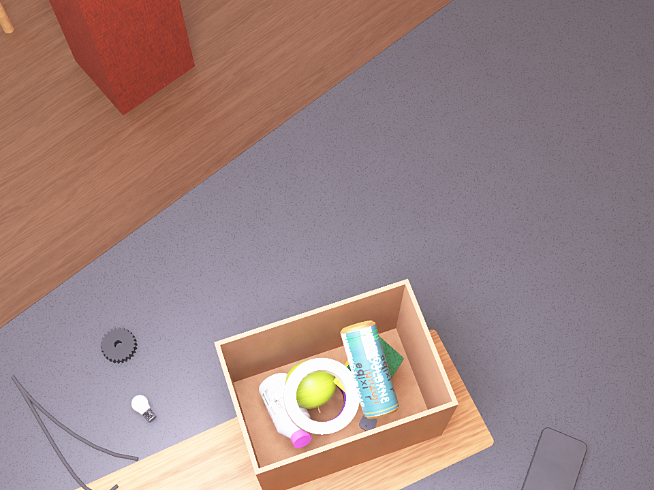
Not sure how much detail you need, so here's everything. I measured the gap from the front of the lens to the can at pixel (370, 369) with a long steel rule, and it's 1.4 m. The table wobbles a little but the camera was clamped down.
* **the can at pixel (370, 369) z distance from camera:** 1.4 m
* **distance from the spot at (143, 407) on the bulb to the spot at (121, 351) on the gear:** 0.11 m
